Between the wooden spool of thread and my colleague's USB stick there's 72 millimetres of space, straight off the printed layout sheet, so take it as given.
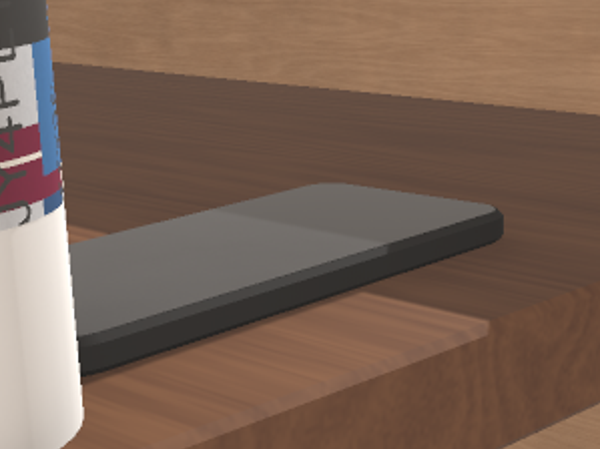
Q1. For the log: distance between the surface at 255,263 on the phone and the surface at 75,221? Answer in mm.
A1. A string stretched from the surface at 255,263 on the phone to the surface at 75,221 would measure 107 millimetres.

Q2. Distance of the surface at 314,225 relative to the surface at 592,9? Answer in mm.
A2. The segment joining the surface at 592,9 and the surface at 314,225 has a length of 537 millimetres.

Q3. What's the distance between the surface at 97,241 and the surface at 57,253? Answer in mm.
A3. The Euclidean distance from the surface at 97,241 to the surface at 57,253 measures 115 millimetres.

